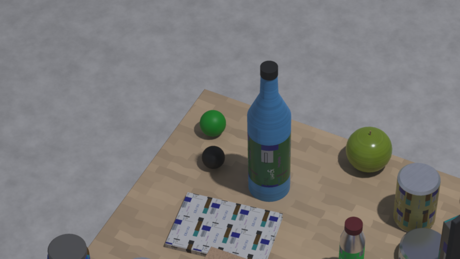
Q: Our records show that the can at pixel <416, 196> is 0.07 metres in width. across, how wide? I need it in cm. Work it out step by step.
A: Real span ≈ 7.0 cm, as given
Answer: 7.0 cm
